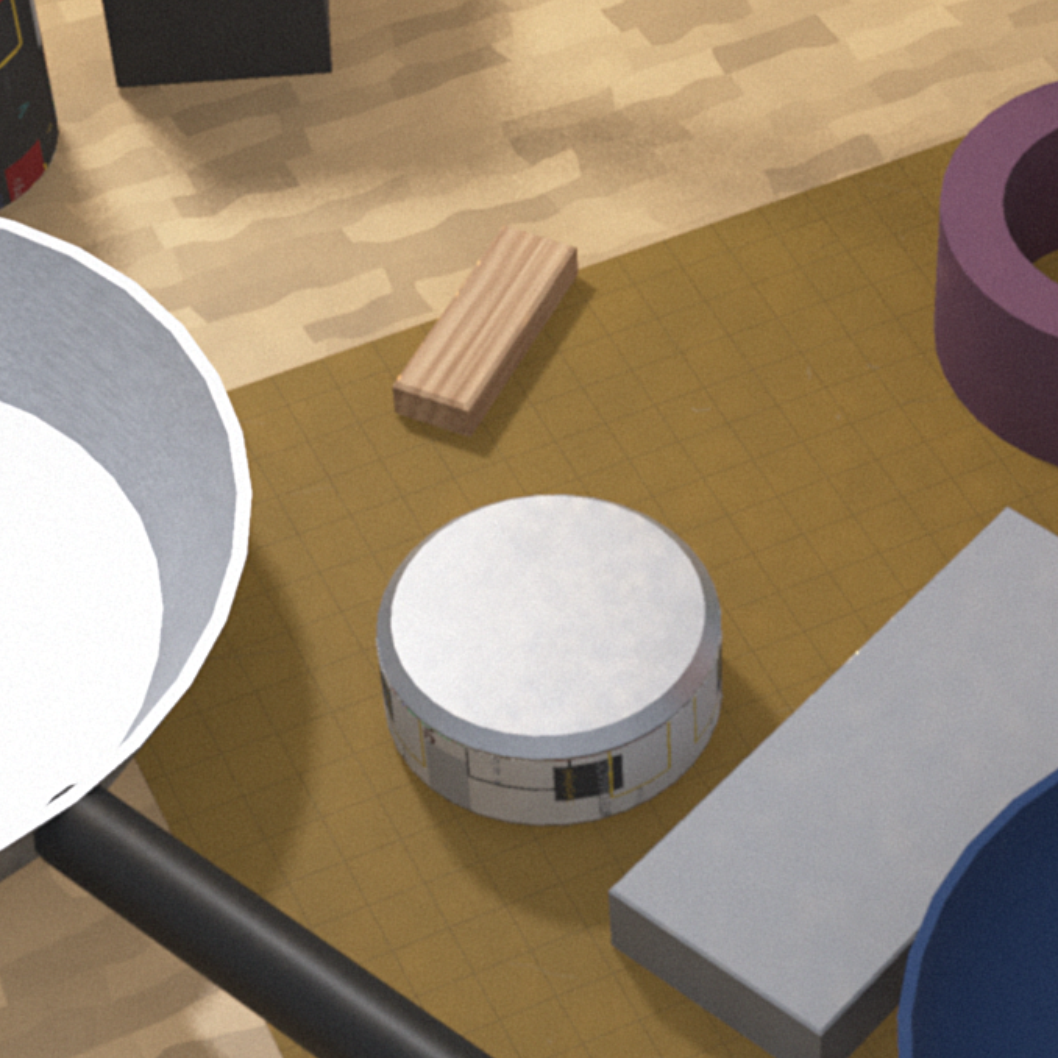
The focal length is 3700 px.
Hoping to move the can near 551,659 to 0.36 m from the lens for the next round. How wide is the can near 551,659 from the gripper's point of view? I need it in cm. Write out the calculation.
Distance ≈ 90.3 cm
Edge pixels: (380, 665), (720, 655)
Size in the image = sqrt((720 - 380)^2 + (665 - 655)^2) = 340 px
Real size = distance * size in the image / focal length = 90.3 * 340 / 3700 = 8.3 cm
